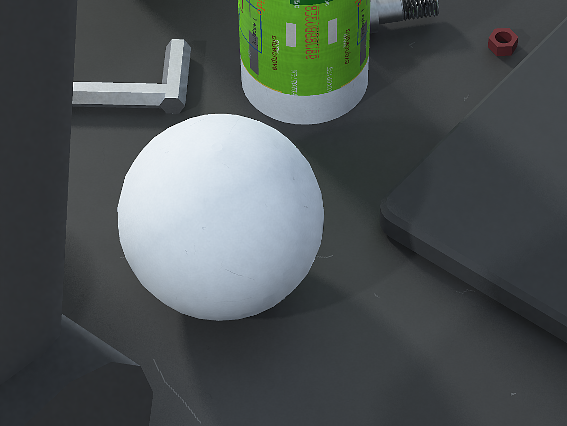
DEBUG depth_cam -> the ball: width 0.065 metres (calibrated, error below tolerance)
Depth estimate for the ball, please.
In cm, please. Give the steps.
Actual size = 6.5 cm (your figure)
Edges: (118, 224), (323, 209)
Apparent size = √((323 − 118)² + (224 − 209)²) = 206 px
Focal length ≈ 1920 px
Depth = focal length × actual size / apparent size = 1920 × 6.5 / 206 = 60.6 cm
